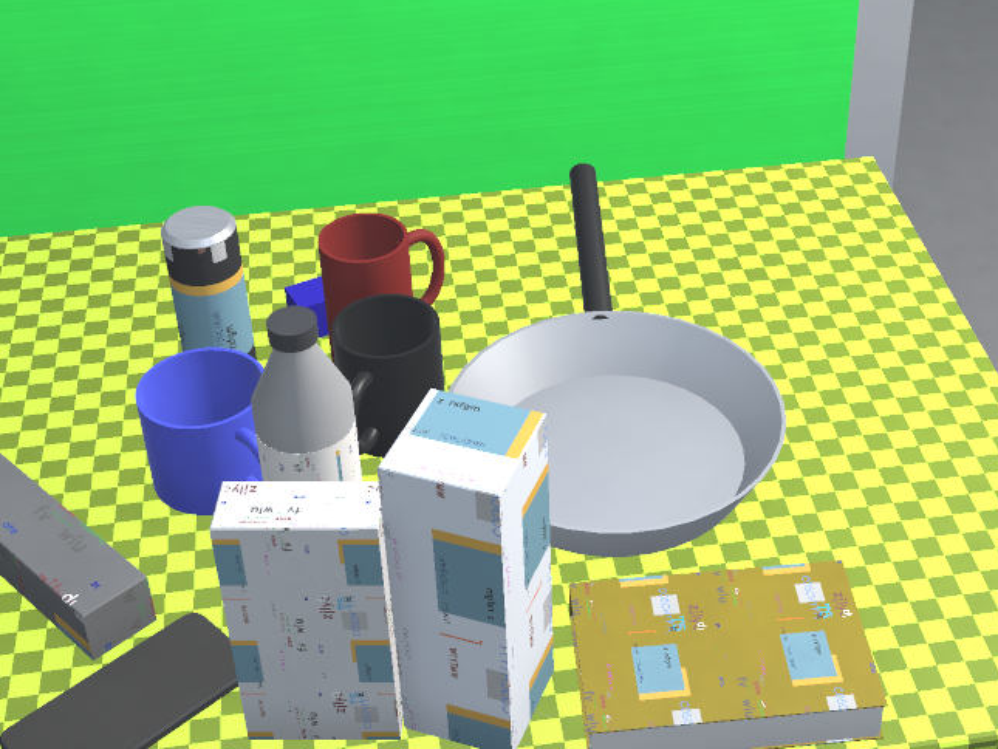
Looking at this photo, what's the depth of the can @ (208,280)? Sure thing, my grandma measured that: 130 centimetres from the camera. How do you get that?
Distance = 130.0 cm (your figure)
Answer: 130.0 cm
